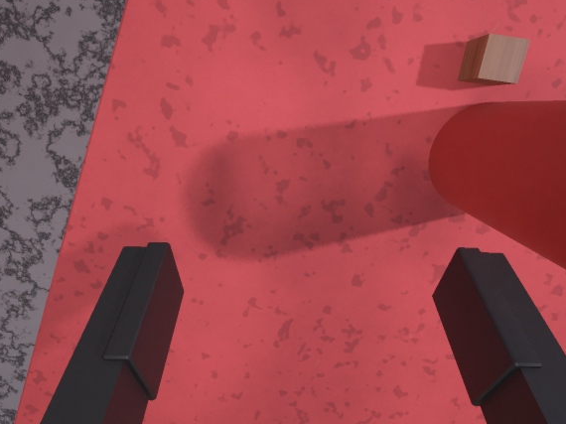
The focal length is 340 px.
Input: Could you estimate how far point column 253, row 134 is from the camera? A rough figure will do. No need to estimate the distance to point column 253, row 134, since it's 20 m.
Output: 20 m can't be right. It looks like about 20 cm.
